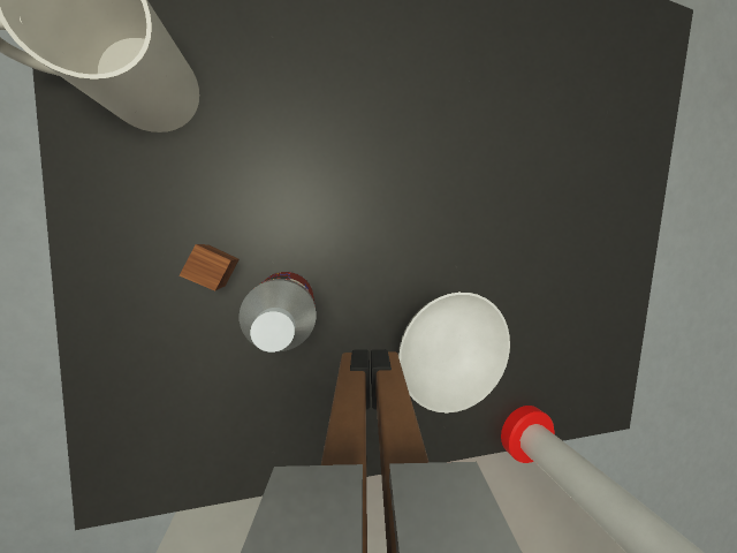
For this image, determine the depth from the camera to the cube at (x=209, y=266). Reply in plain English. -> Roughly 26.1 cm.
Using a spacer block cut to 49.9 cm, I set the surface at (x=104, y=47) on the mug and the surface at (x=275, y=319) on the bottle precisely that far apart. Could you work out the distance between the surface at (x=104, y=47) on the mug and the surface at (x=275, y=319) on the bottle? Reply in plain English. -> Using the given value, 49.9 cm.
